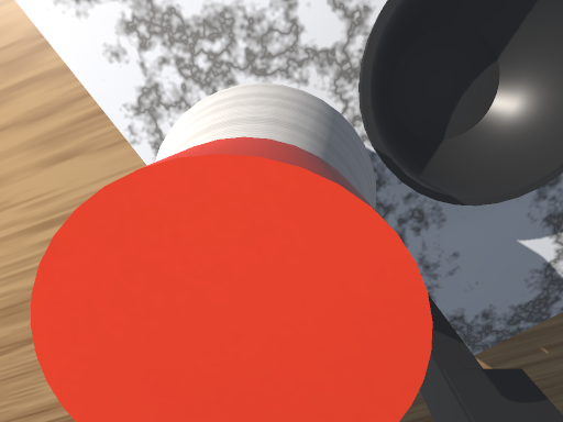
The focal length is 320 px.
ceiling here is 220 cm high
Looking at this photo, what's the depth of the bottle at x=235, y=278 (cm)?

2.3

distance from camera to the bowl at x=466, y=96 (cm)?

14.1

